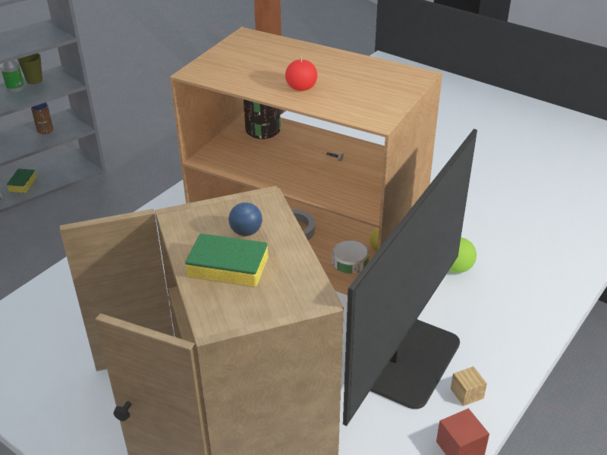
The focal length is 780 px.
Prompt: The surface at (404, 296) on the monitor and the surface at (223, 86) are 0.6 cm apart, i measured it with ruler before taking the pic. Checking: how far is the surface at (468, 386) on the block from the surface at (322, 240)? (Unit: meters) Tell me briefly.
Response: It's about 0.6m.

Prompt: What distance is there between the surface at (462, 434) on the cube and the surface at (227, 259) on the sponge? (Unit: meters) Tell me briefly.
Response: I'd say 0.5m.

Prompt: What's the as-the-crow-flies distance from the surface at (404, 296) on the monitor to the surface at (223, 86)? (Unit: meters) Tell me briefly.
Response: That 0.6 cm doesn't fit this picture. I'd estimate 0.6m.

